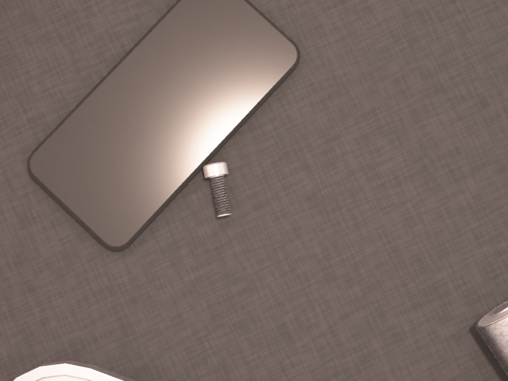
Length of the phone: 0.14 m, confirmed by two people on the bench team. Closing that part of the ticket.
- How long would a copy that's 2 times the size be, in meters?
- 0.28 m
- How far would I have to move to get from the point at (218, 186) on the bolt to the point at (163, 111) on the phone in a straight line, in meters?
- ~0.05 m
